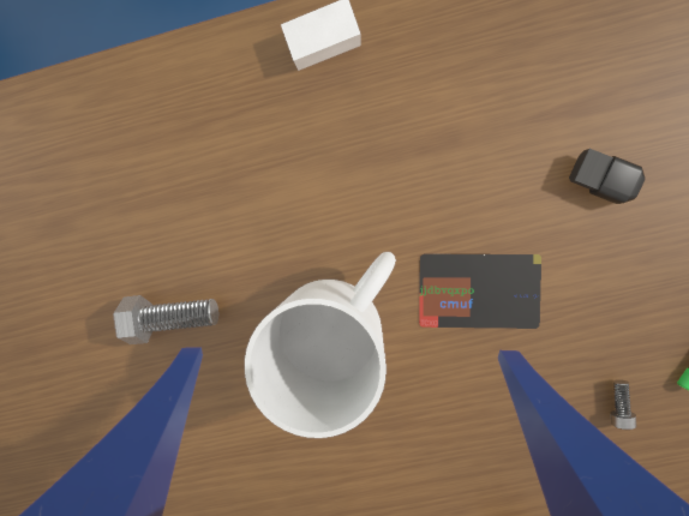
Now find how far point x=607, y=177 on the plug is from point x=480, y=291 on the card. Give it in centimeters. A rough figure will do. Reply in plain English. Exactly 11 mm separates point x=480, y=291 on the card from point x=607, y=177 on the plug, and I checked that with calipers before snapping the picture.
That 11 mm doesn't fit this picture. I'd estimate 11 cm.
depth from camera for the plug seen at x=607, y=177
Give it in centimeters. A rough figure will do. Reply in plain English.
Roughly 31 cm.
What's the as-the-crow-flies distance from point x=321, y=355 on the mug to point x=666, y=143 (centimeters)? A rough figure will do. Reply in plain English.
It comes to 28 cm.
